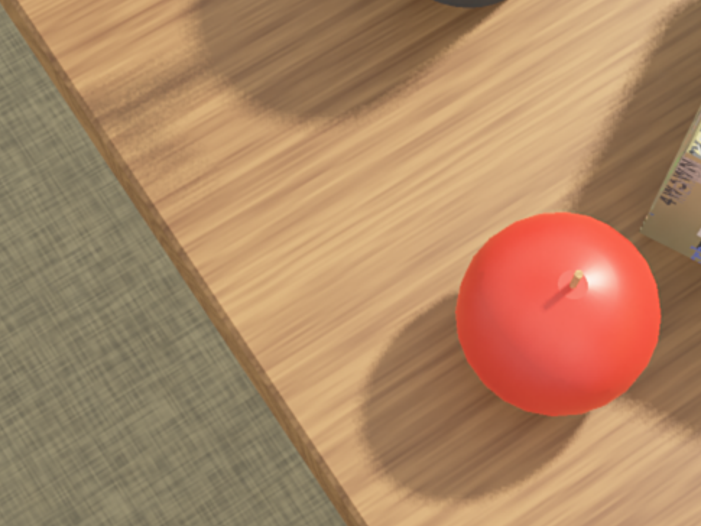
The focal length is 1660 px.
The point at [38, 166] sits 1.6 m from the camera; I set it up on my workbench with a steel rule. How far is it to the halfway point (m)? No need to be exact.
0.8 m

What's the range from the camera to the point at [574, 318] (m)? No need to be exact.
Around 0.63 m

